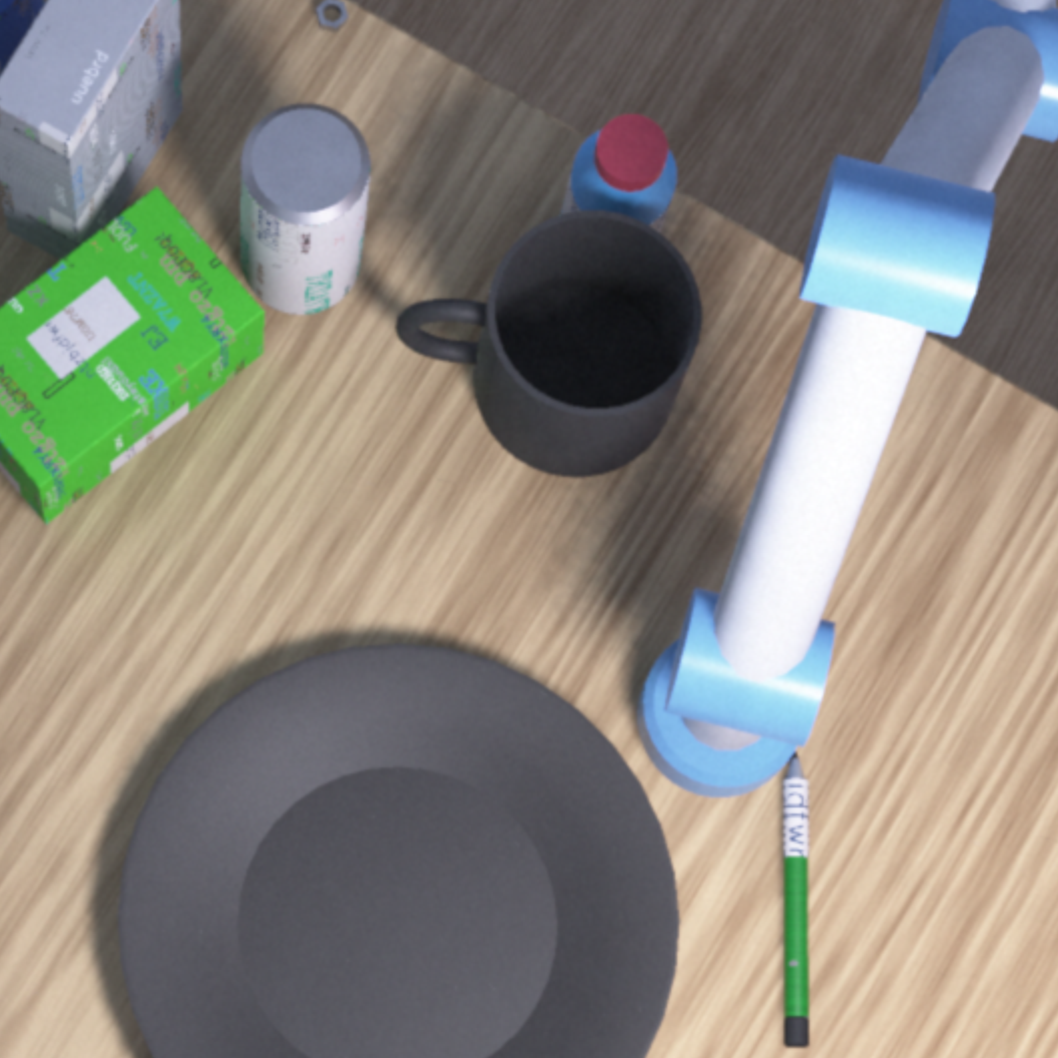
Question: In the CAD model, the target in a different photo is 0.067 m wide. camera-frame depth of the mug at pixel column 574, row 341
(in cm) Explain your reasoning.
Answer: Physical span: about 11.6 cm
Opposite edges: (483, 420), (669, 241)
Span in the image = sqrt((669 - 483)^2 + (420 - 241)^2) = 258 px
Focal length: about 4010 px
Distance from the camera = focal length * physical span / span in the image = 4010 * 11.6 / 258 = 180.3 cm
